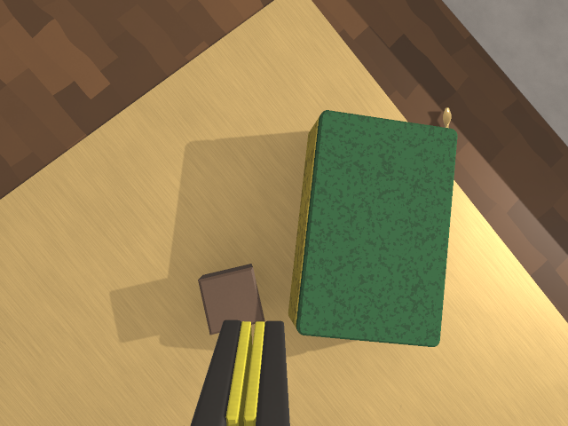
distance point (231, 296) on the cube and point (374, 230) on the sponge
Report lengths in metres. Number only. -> 0.072
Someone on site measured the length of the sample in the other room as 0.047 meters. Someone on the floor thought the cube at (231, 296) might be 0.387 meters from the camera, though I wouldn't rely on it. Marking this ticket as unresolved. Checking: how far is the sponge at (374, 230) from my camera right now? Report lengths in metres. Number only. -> 0.183
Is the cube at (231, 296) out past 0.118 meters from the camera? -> Yep.
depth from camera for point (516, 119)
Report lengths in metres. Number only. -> 0.235
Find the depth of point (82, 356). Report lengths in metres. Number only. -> 0.201
